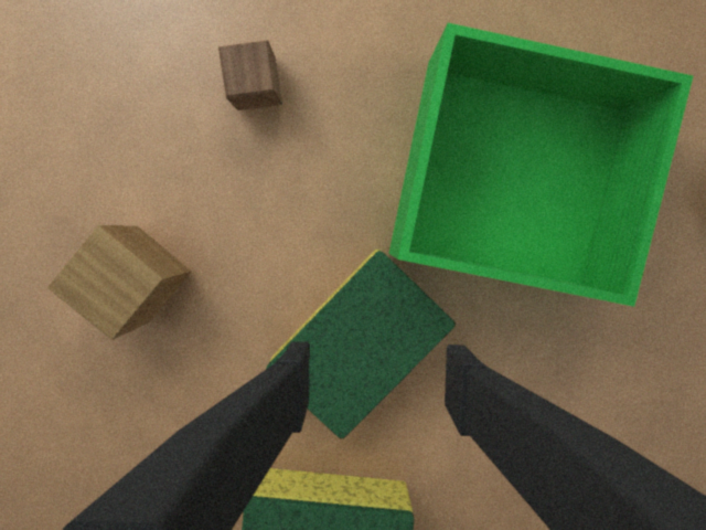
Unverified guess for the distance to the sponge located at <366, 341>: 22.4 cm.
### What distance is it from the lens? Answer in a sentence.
I'd estimate 27.6 cm.

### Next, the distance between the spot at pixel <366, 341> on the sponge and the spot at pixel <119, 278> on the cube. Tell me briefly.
Looks like 15.1 cm.

